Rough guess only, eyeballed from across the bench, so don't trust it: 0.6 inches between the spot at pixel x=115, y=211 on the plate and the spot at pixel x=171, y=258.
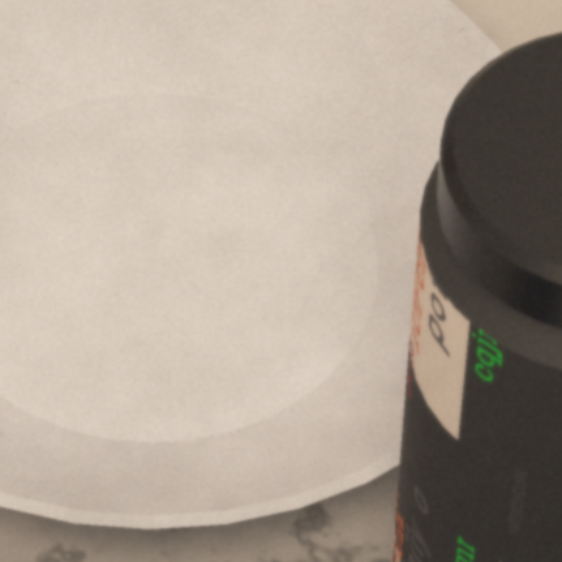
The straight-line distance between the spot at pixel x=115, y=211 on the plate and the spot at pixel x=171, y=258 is 0.7 inches.
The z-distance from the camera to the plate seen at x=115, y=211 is 31.3 inches.
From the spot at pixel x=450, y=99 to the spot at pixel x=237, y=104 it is 1.8 inches.
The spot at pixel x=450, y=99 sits 31.4 inches from the camera.
